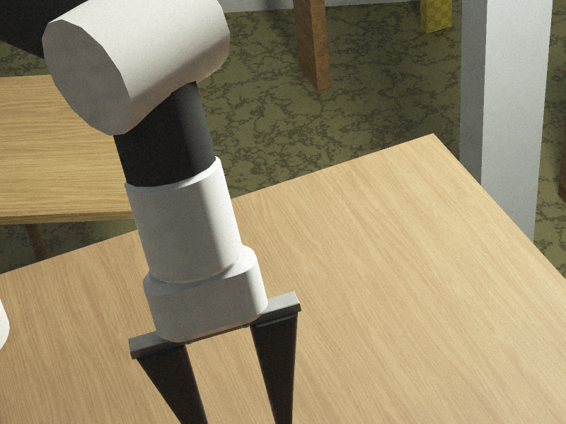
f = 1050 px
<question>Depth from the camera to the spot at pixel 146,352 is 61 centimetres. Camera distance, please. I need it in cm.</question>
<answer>61</answer>
